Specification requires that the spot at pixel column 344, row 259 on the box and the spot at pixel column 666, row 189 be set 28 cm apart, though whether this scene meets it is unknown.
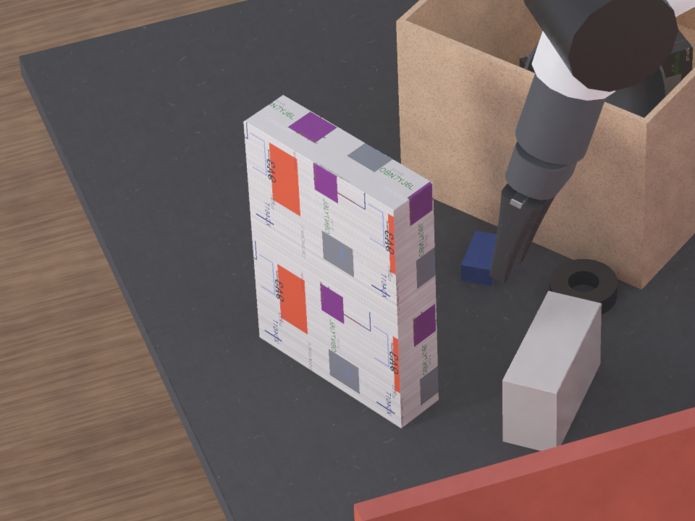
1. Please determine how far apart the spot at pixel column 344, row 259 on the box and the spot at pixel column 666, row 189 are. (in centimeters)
roughly 38 cm
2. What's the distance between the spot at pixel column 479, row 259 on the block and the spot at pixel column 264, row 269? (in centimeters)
roughly 25 cm
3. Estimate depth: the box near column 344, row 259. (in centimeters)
roughly 320 cm
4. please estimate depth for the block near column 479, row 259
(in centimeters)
roughly 344 cm
